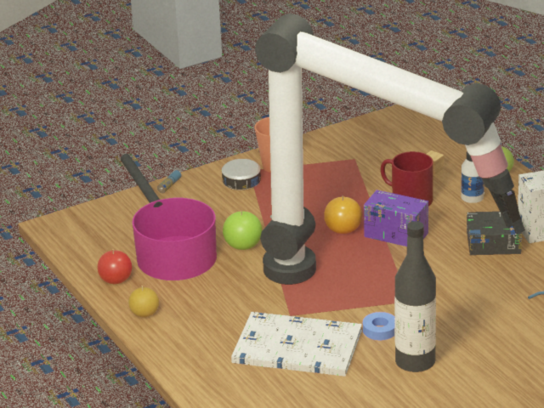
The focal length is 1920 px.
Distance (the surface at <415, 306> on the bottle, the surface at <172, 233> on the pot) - 0.7 meters
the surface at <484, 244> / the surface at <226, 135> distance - 2.01 meters
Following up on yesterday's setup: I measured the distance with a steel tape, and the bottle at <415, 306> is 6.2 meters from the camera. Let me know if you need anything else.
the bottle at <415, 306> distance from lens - 6.2 meters
